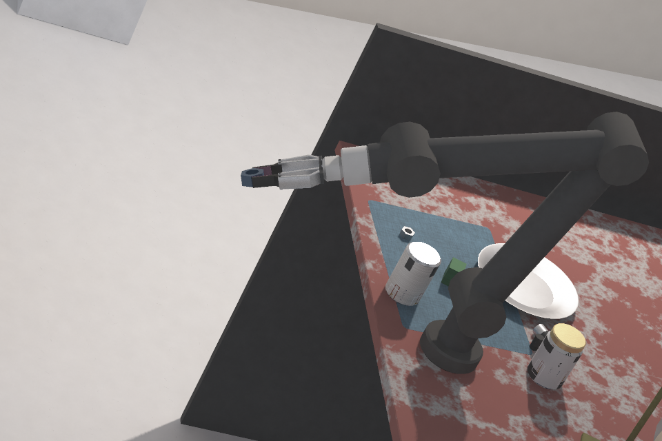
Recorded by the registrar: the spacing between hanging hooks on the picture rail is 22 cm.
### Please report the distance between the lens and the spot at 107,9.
Roughly 620 cm from the viewpoint.

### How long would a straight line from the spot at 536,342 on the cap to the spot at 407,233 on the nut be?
It's about 36 cm.

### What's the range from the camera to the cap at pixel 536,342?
That's 415 cm.

